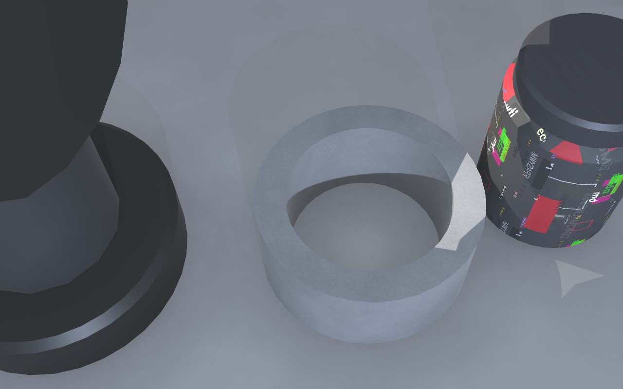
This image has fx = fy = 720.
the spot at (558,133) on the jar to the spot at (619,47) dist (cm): 4.7
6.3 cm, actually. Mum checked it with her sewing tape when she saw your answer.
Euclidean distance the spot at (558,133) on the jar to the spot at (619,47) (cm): 6.3
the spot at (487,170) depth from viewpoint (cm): 46.3
